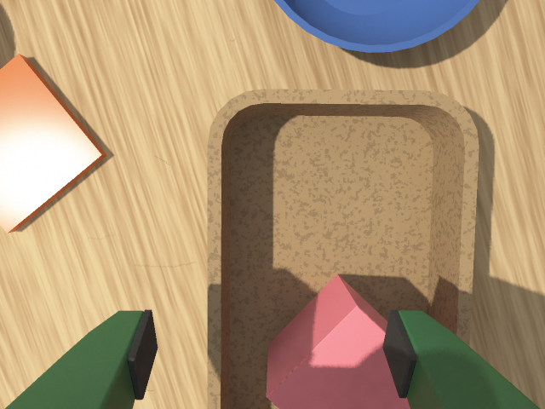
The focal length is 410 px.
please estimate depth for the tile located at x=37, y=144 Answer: ~19.4 cm.
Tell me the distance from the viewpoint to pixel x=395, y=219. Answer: ~19.8 cm.
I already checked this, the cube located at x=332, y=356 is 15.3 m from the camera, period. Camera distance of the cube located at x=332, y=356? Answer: 15.3 m can't be right. It looks like about 15.3 cm.
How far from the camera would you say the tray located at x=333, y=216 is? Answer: ~19.8 cm.
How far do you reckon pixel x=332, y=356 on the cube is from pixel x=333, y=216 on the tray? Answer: ~6.9 cm.
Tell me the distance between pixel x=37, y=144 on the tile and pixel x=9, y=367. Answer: ~11.5 cm.
